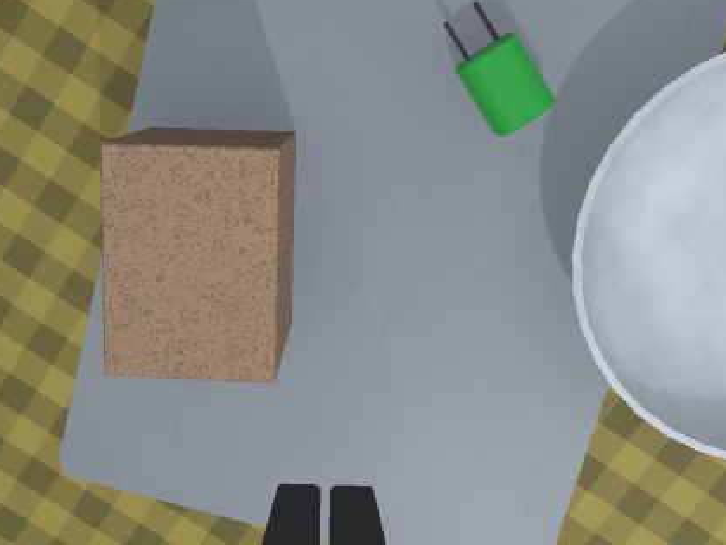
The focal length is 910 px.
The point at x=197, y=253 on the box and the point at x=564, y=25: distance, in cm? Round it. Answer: 17 cm
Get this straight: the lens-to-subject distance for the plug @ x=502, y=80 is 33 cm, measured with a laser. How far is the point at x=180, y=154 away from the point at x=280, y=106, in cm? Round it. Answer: 8 cm
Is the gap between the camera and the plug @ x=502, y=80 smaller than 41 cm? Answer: yes
